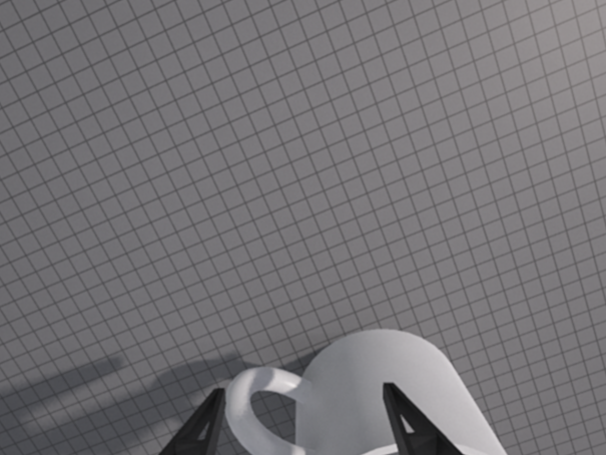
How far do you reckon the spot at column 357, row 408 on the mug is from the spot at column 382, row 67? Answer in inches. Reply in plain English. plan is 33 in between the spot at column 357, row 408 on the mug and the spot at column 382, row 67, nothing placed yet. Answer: approx 5.4 in
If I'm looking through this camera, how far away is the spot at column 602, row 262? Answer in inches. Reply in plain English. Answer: I'd say 8.2 in.
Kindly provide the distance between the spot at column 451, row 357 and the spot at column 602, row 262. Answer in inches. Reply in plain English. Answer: Somewhere around 3.3 in.
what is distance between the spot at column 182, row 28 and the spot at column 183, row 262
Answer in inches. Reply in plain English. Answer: My estimate is 4 in.
